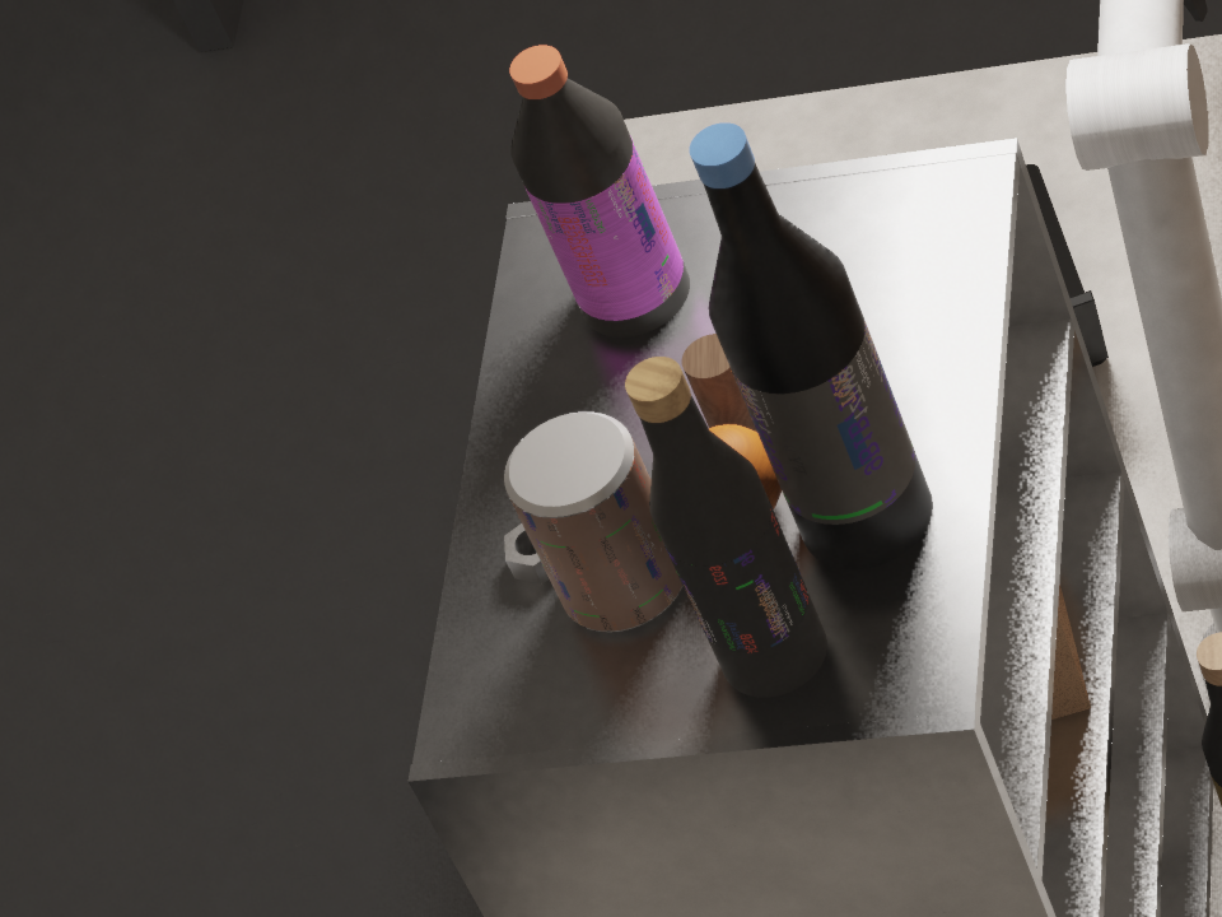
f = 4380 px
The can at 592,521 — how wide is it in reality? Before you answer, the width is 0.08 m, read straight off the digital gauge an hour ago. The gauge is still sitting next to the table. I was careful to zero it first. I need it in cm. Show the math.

True size ≈ 8.0 cm (as stated)
There's nothing to calculate: the width is 8.0 cm.
